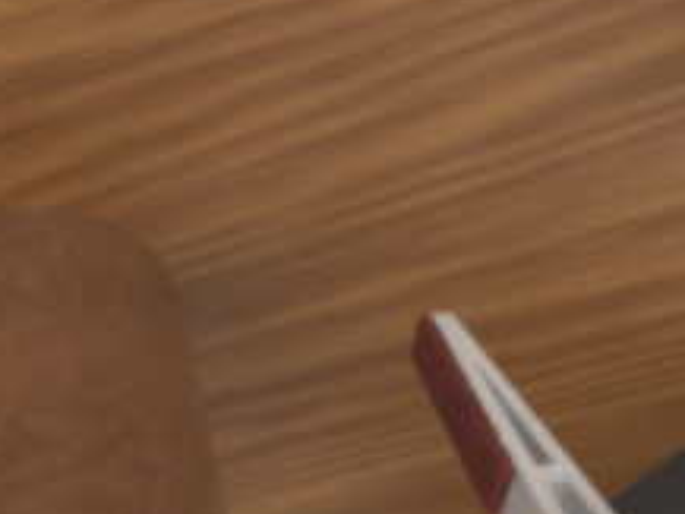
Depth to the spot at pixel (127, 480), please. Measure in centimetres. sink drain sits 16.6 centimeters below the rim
Its depth is about 9.5 centimeters.
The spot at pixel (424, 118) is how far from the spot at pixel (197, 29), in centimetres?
They're about 3.9 centimeters apart.
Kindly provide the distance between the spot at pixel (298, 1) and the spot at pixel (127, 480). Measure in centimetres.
That's roughly 6.8 centimeters.
